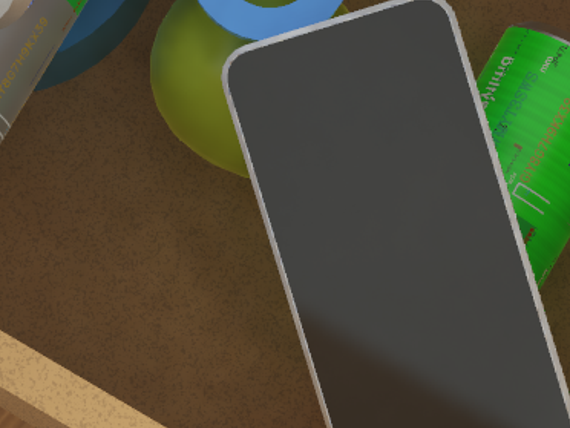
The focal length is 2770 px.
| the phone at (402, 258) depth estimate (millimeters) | 861 |
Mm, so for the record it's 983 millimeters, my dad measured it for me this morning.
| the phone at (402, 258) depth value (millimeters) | 983 |
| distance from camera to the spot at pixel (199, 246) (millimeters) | 1085 |
